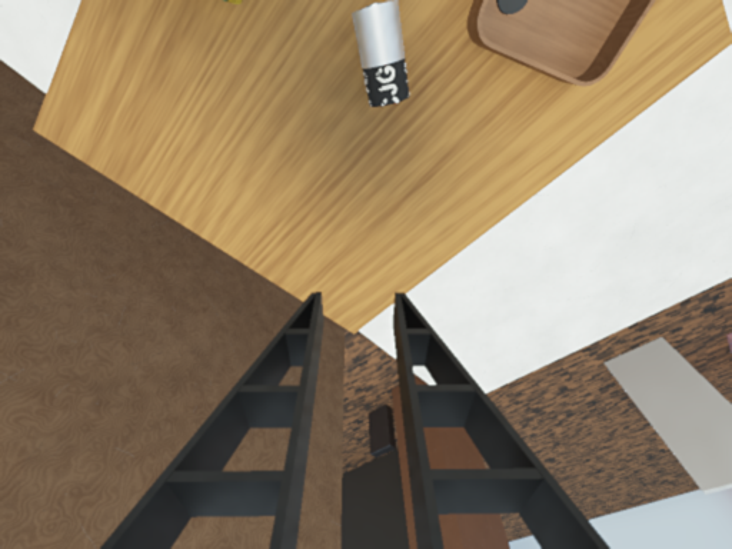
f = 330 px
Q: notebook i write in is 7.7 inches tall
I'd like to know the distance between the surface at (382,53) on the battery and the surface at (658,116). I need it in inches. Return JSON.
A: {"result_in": 10.3}
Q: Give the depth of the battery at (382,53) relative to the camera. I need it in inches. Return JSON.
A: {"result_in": 9.2}
